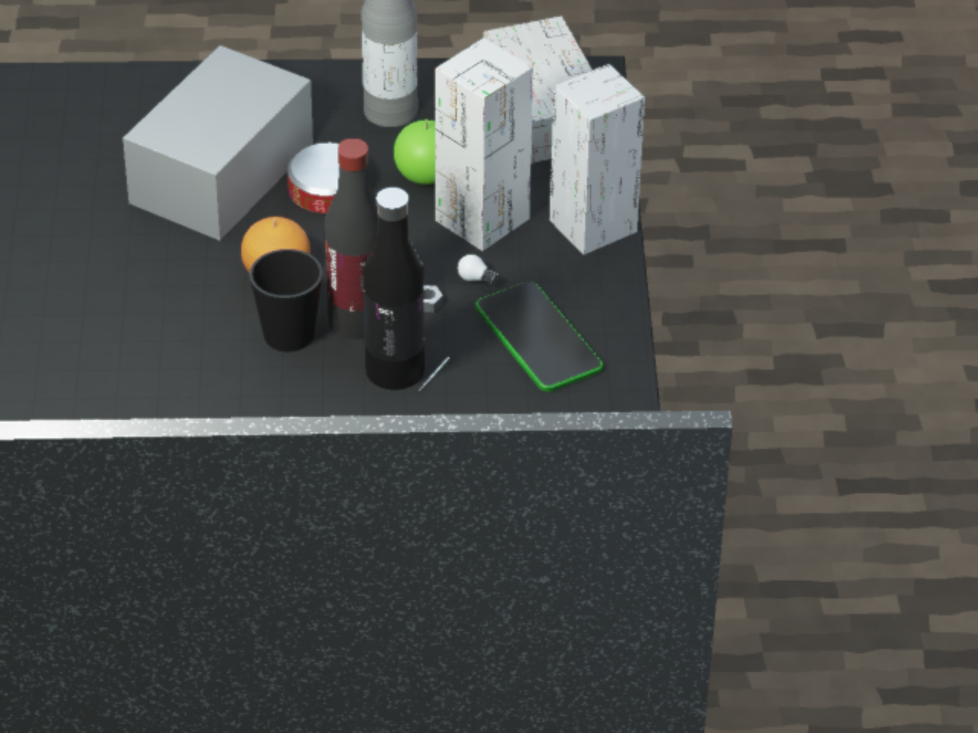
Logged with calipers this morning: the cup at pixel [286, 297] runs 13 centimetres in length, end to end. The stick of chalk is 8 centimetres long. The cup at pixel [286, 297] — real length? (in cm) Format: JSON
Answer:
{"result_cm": 13}
